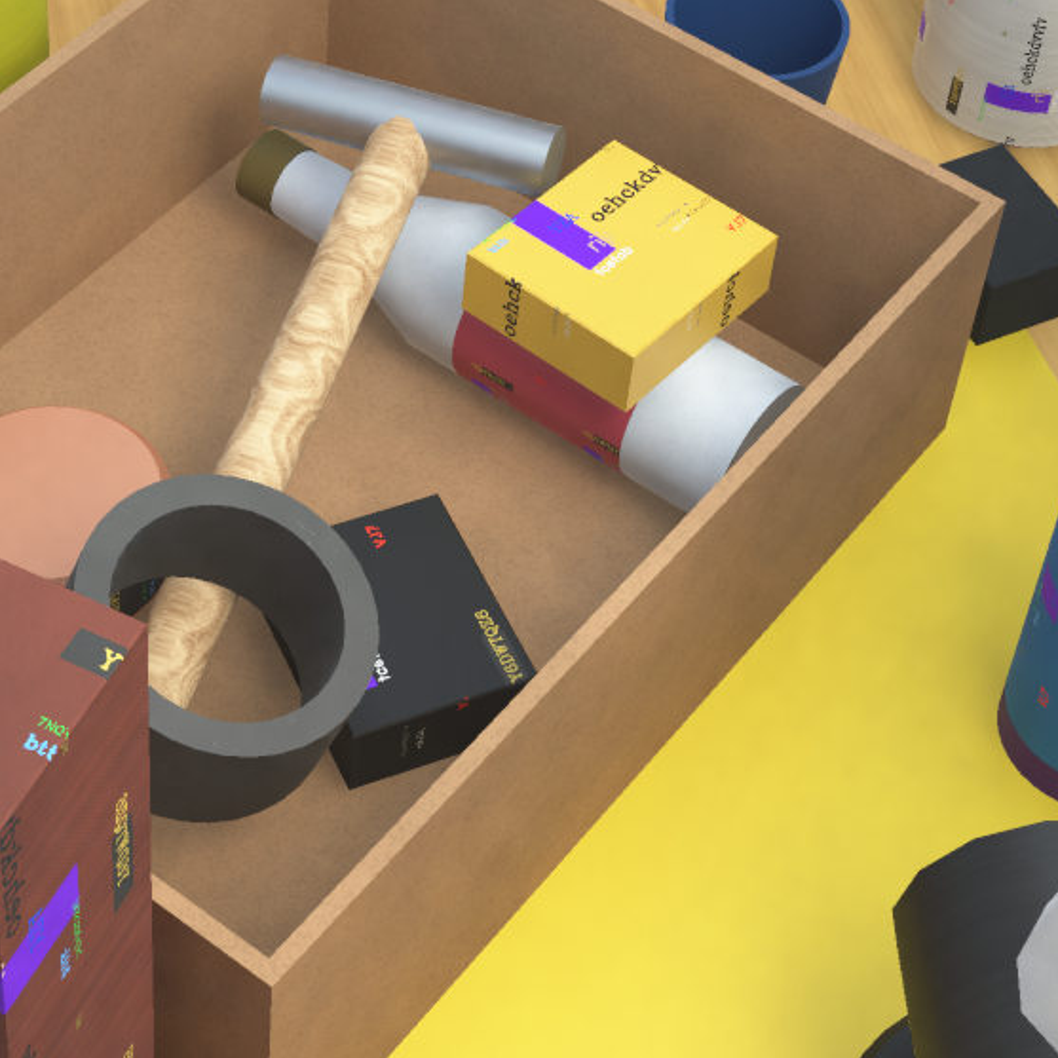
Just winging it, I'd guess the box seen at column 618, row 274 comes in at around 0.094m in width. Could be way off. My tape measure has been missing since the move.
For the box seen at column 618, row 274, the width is 0.081m.
